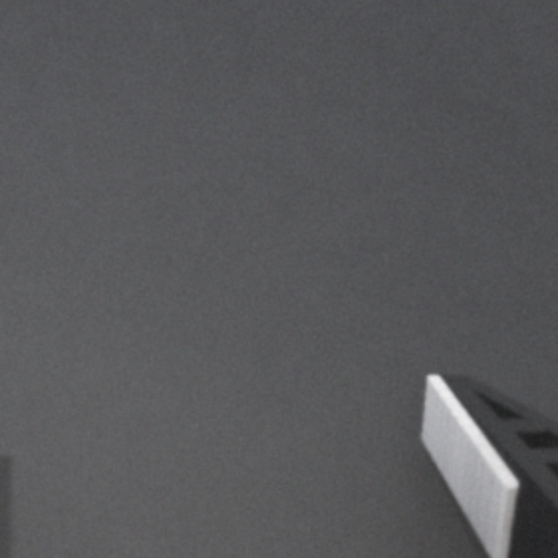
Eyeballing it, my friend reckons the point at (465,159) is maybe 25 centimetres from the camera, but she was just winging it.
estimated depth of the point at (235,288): 15.8 centimetres
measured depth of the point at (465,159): 18.9 centimetres
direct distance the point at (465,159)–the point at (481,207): 1.7 centimetres
